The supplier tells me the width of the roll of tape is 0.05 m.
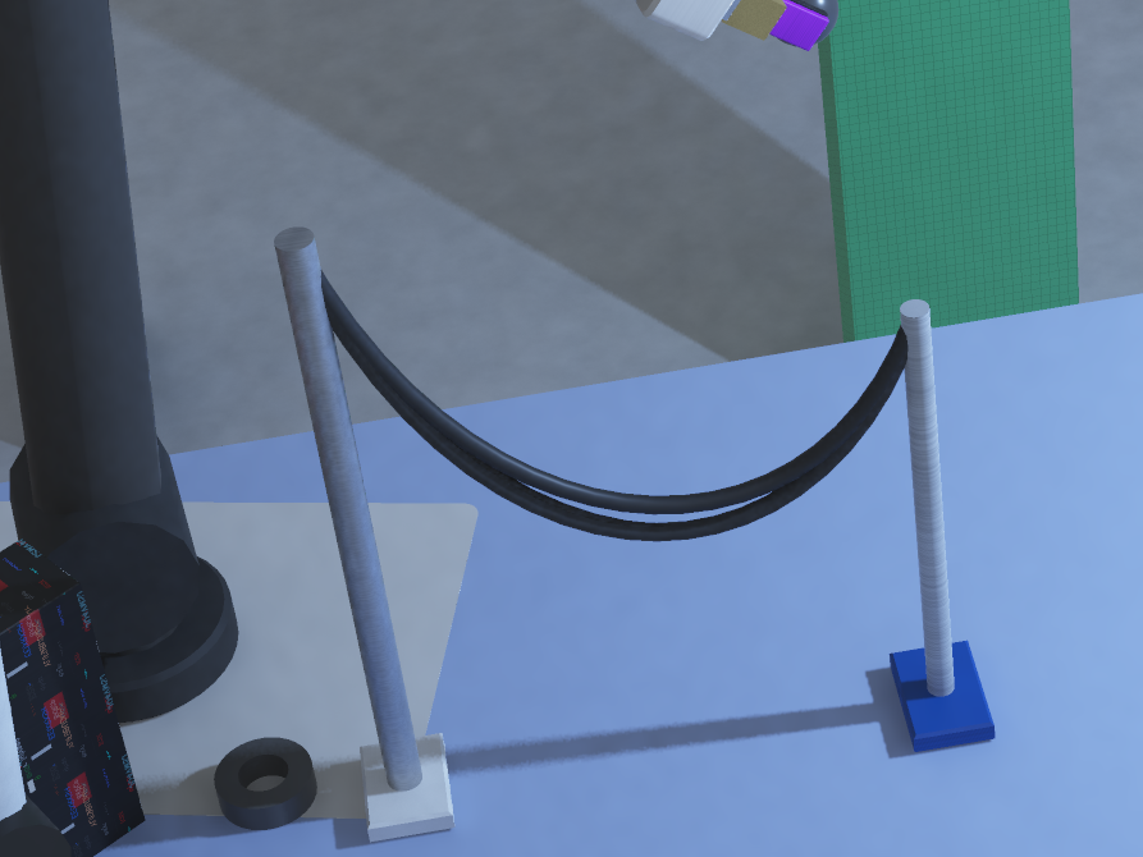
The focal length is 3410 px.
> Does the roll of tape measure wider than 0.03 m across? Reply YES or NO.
YES.
